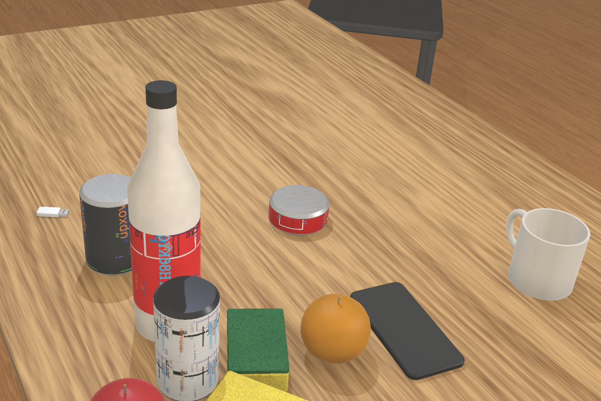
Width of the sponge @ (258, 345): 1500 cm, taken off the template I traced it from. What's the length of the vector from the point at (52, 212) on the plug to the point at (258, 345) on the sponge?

about 40.4 cm

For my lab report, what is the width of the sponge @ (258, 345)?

It looks closer to 6.5 cm, so I'd double-check that 1500 cm.

